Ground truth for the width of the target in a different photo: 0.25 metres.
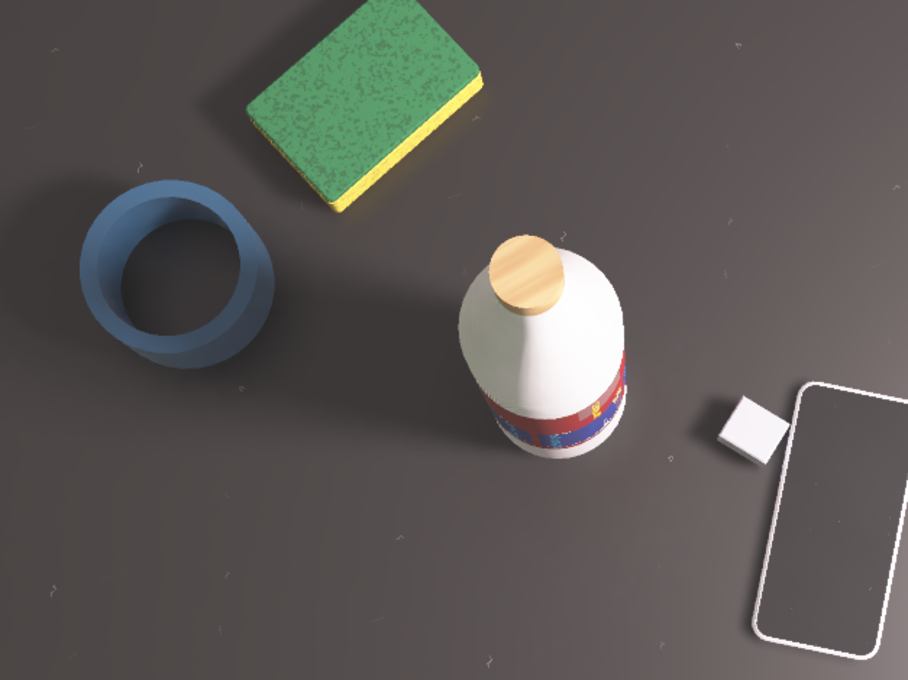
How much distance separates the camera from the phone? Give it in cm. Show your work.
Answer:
Real size ≈ 14.6 cm
Edges: (812, 648), (864, 390)
Apparent size = √((864 - 812)² + (648 - 390)²) = 263 px
Focal length ≈ 1940 px
Depth = focal length × real size / apparent size = 1940 × 14.6 / 263 = 107.7 cm
